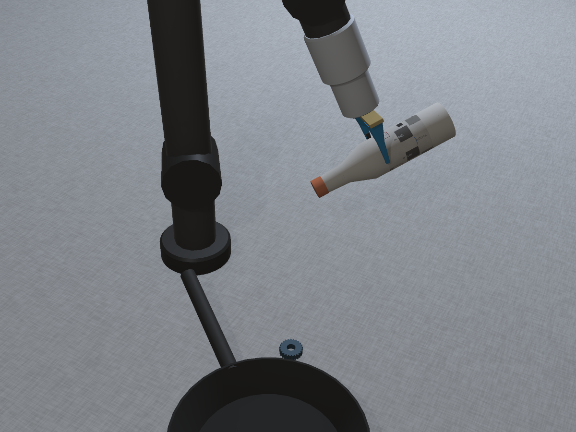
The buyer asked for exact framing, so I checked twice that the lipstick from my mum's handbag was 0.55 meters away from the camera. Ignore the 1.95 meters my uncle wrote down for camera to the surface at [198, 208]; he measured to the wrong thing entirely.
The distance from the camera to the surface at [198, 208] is 1.03 meters.
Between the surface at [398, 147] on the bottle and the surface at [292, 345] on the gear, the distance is 0.34 meters.
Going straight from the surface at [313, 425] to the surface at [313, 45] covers 0.5 meters.
